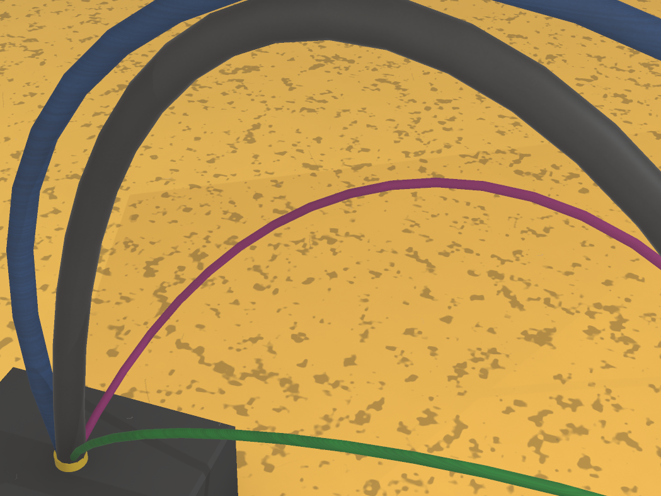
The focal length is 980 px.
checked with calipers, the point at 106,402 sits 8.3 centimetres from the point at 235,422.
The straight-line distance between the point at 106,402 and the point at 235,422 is 8.3 centimetres.
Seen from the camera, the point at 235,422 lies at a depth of 41.8 centimetres.
